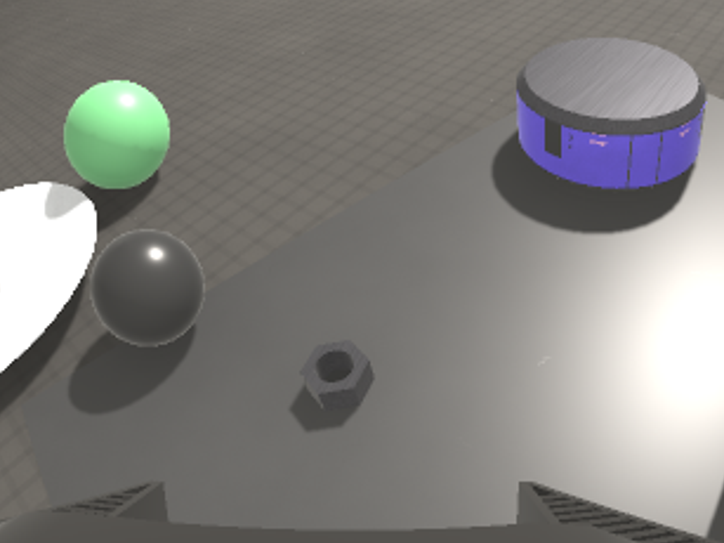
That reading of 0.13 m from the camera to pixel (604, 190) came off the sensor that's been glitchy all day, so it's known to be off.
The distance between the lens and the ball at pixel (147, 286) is 0.2 m.
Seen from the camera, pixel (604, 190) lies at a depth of 0.24 m.
